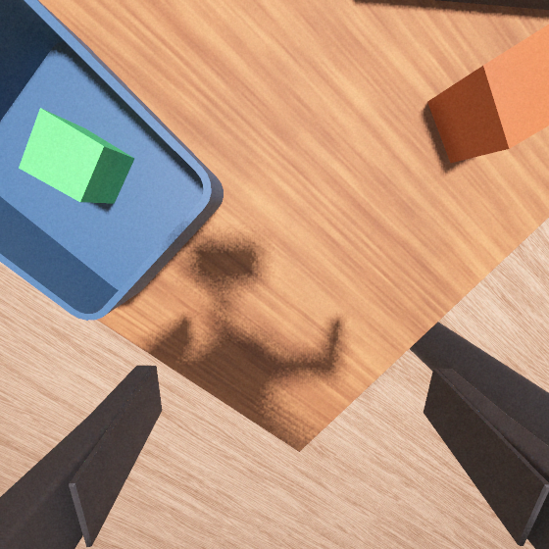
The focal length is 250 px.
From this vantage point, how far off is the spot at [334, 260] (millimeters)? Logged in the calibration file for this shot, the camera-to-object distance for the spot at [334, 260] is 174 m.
I think there's been a mix-up: it looks like 174 millimeters, not 174 m.
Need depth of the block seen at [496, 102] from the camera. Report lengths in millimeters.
About 117 millimeters
